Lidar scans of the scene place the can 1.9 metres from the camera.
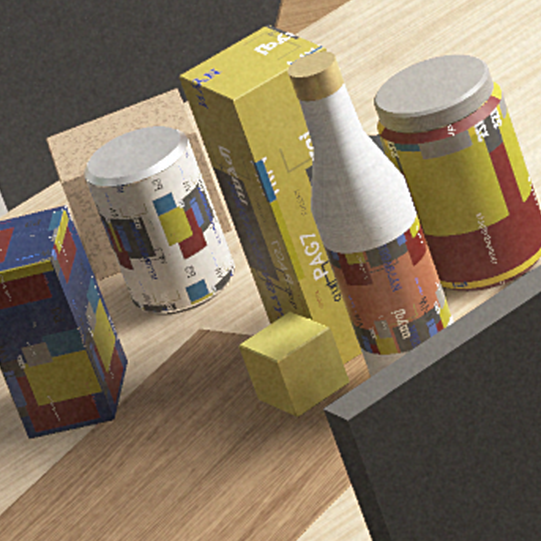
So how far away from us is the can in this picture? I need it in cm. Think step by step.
Distance from the camera: about 190.0 cm (given)
Answer: 190.0 cm
